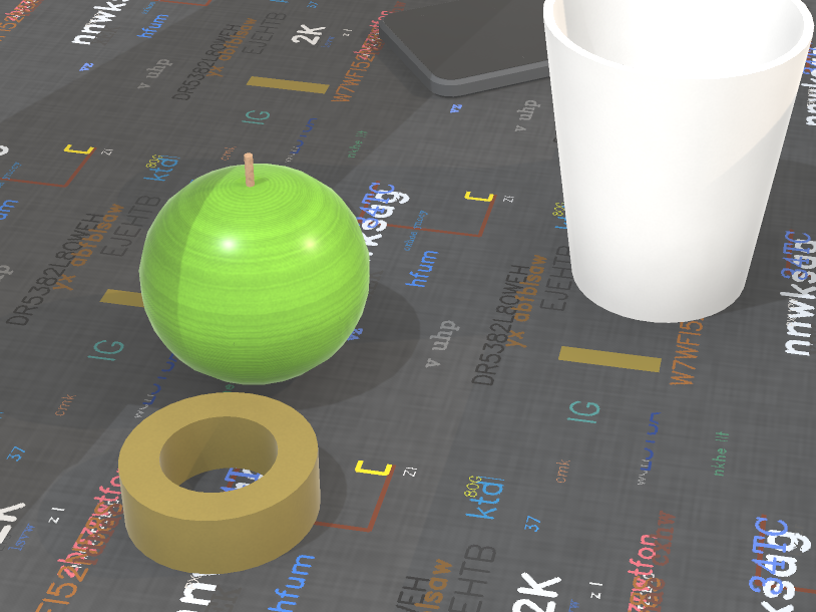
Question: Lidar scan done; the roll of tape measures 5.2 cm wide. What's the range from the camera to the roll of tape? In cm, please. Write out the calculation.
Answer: Physical size = 5.2 cm (from the question)
Edges: (121, 495), (318, 470)
Apparent size = √((318 - 121)² + (495 - 470)²) = 199 px
Focal length ≈ 1760 px
Depth = focal length × physical size / apparent size = 1760 × 5.2 / 199 = 46.0 cm
